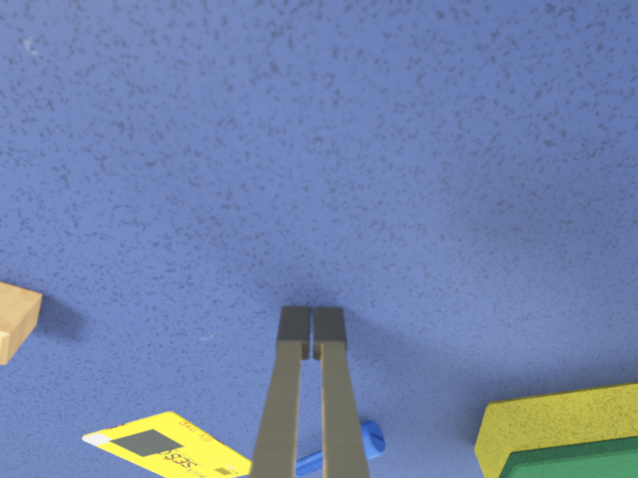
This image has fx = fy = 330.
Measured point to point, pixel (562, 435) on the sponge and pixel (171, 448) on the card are 188 mm apart.
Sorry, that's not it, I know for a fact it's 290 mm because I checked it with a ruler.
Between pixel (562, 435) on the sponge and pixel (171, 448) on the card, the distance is 290 mm.
